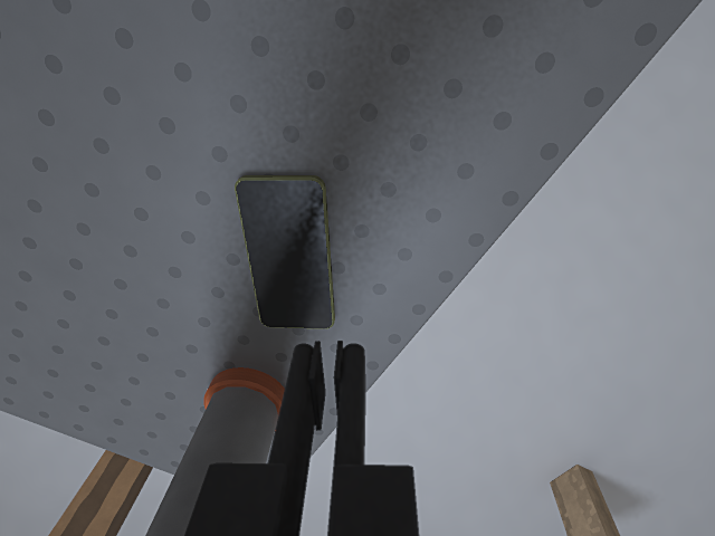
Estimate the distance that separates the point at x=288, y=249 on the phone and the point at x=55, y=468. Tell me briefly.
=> The distance is about 253.3 cm.
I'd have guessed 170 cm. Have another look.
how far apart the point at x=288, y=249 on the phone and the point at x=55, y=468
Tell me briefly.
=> Straight line: 253.3 cm.
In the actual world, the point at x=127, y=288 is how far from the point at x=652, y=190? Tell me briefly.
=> They're about 130 cm apart.
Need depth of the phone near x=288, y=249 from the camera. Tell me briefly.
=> Somewhere near 35 cm.
